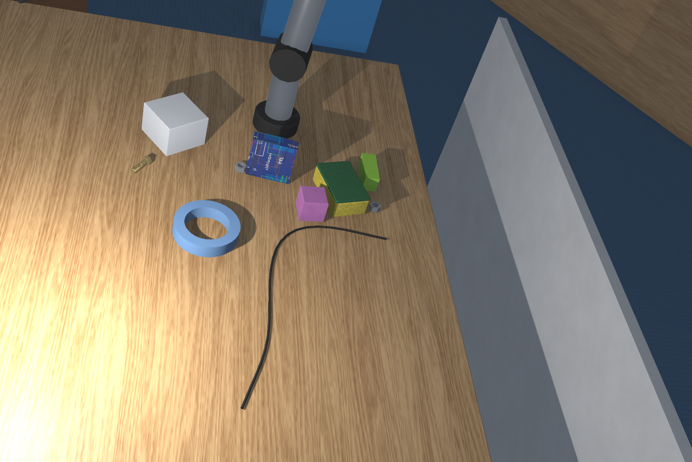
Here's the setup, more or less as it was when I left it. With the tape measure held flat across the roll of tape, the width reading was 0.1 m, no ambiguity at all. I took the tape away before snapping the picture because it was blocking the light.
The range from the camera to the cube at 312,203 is 1.3 m.
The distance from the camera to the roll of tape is 1.2 m.
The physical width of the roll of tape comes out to 0.1 m.
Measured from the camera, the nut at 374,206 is 1.4 m away.
